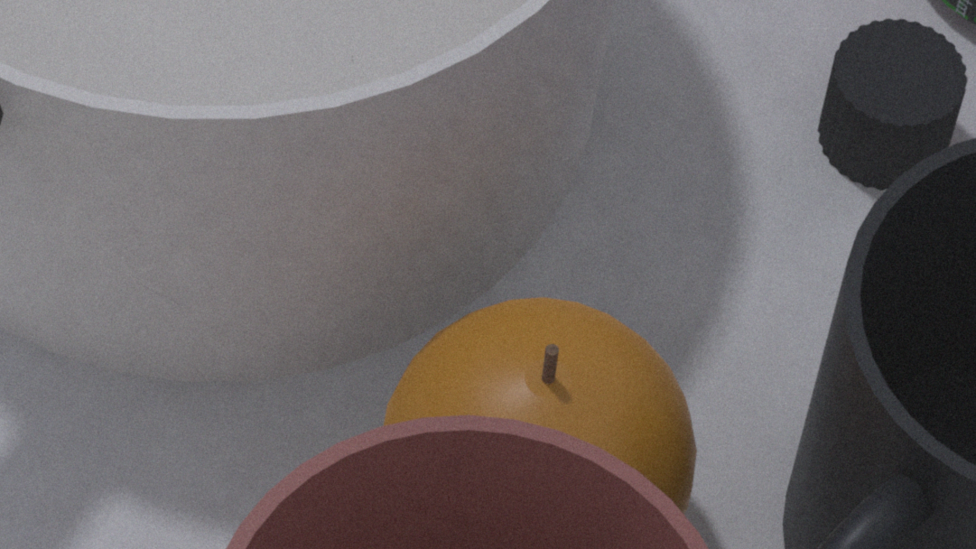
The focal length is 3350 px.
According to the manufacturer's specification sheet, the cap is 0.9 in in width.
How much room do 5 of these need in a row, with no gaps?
That comes to 4.5 in.

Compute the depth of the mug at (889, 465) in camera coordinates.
Seen from the camera, the mug at (889, 465) lies at a depth of 19.4 in.

